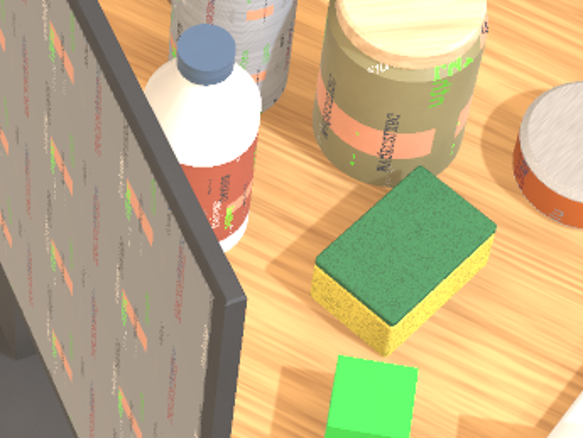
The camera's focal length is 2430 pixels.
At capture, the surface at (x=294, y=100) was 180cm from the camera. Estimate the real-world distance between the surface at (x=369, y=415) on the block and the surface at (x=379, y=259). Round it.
12cm.
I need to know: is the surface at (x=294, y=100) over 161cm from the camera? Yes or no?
Yes.
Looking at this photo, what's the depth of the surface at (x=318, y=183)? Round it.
176cm.
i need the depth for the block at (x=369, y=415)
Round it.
160cm.
